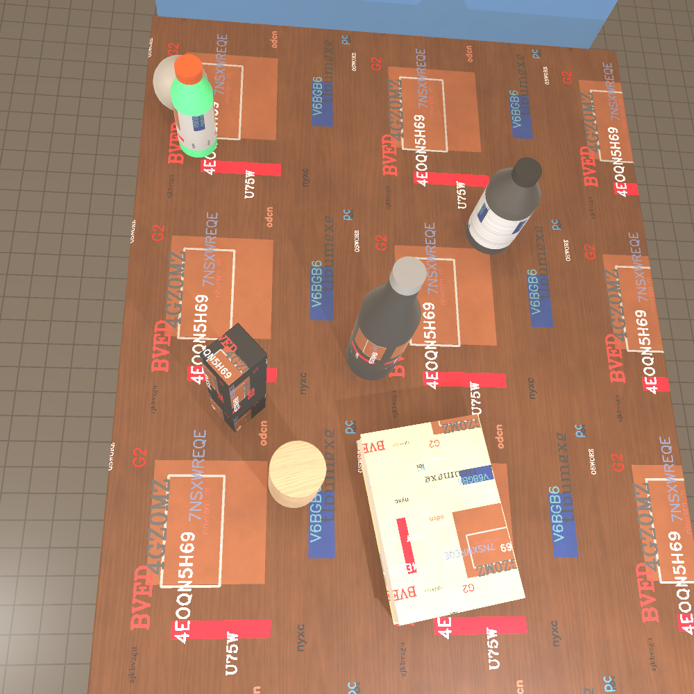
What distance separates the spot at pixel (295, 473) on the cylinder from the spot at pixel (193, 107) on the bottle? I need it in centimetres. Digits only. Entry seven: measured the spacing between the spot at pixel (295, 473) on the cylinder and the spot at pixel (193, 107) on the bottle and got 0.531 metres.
53.1
